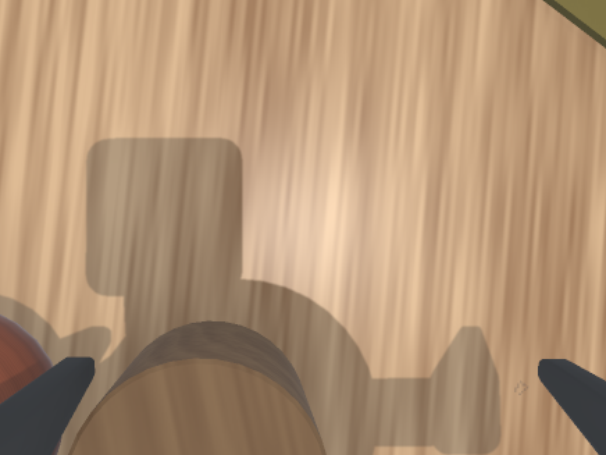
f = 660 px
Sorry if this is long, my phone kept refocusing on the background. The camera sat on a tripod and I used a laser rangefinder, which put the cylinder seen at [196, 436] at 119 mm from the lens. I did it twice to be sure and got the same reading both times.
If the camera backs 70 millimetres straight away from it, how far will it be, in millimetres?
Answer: 189 millimetres
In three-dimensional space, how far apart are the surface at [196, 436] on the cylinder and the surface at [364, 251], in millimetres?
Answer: Approx. 70 millimetres
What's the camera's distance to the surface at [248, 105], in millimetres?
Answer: Approx. 168 millimetres
